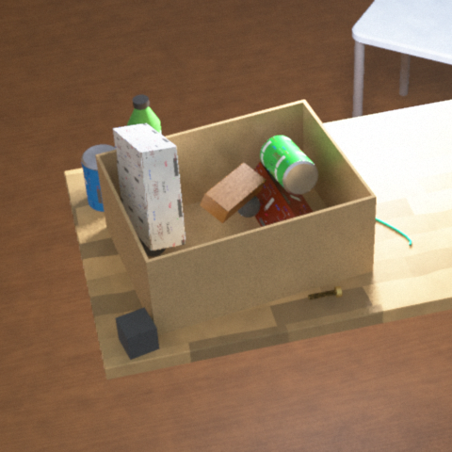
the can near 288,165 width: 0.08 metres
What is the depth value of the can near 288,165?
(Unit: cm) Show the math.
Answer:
Actual size ≈ 8.0 cm (your figure)
Opposite edges: (275, 177), (302, 152)
Apparent size = sqrt((302 - 275)^2 + (177 - 152)^2) = 37 px
Focal length ≈ 1180 px
Distance = focal length * actual size / apparent size = 1180 * 8.0 / 37 = 255.1 cm
